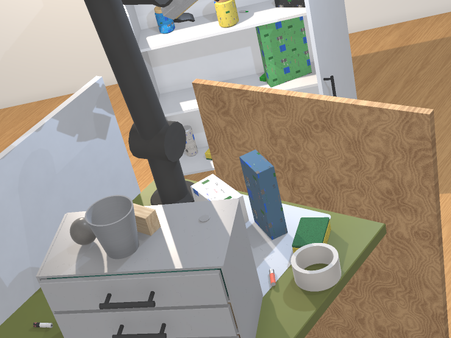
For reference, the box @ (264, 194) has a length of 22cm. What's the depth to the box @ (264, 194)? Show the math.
Actual span ≈ 22.0 cm (your figure)
Edges: (253, 150), (274, 238)
Span in pixels = √((274 − 253)² + (238 − 150)²) = 90 px
Focal length ≈ 860 px
Depth = focal length × actual span ÷ span in pixels = 860 × 22.0 ÷ 90 = 210.2 cm
